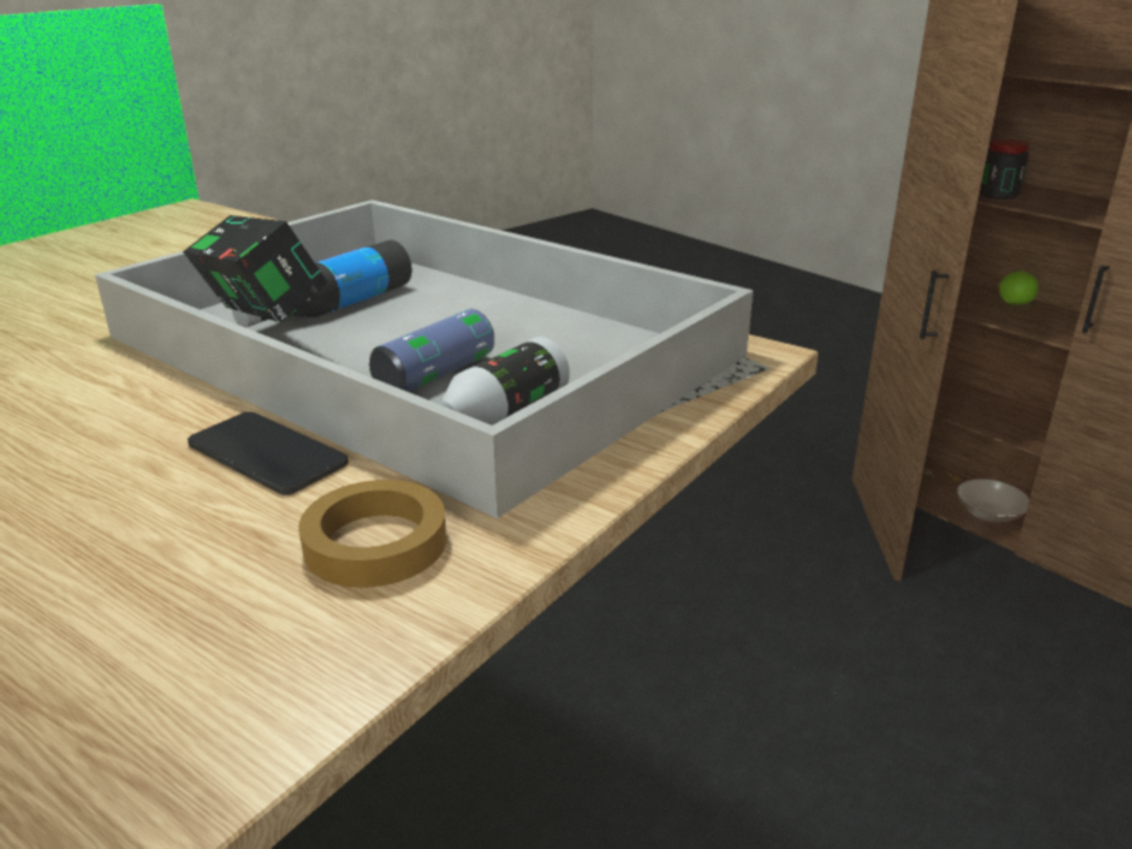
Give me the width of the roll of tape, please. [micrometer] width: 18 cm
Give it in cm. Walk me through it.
Actual size = 18.0 cm (as stated)
Answer: 18.0 cm
